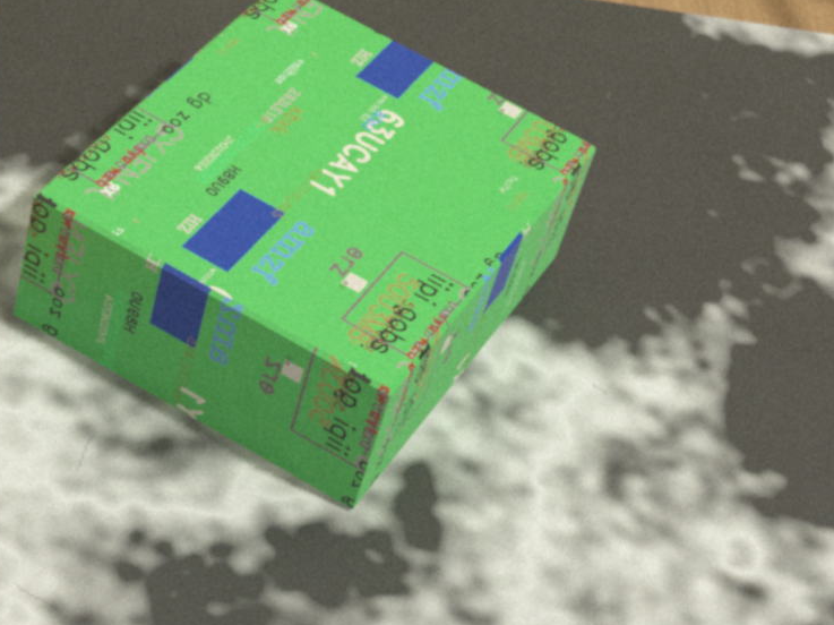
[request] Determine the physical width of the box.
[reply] approximately 7.6 cm
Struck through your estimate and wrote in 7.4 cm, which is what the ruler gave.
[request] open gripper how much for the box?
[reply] 7.4 cm
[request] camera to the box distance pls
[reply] approximately 38.5 cm
